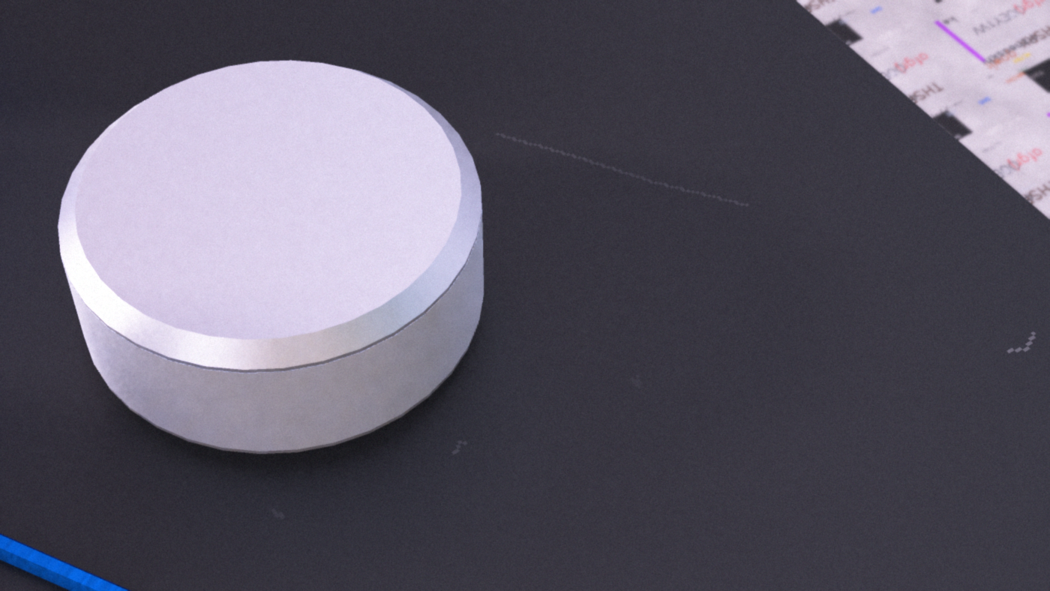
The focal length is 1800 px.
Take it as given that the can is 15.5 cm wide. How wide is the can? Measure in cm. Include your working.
Real size ≈ 15.5 cm (as stated)
There's nothing to calculate: the width is 15.5 cm.
